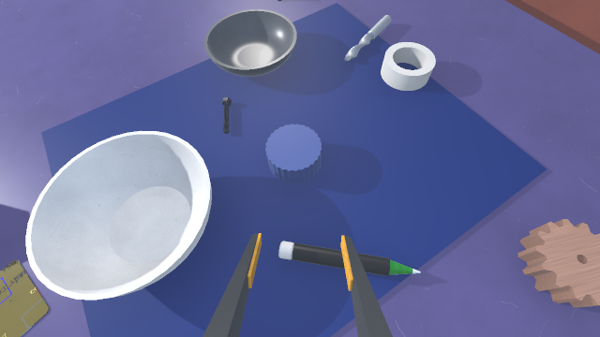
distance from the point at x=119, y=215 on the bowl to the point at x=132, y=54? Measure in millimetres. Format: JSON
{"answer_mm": 201}
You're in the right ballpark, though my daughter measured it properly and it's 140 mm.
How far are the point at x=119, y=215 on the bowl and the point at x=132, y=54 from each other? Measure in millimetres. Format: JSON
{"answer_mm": 140}
